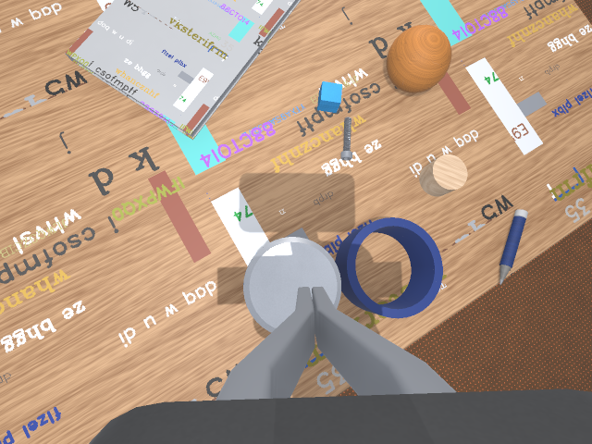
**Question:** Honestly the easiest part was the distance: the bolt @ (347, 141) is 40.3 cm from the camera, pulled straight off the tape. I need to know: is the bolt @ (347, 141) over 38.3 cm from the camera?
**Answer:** yes

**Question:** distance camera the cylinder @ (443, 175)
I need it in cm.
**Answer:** 38.5

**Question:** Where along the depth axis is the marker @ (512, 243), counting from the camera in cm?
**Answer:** 40.3

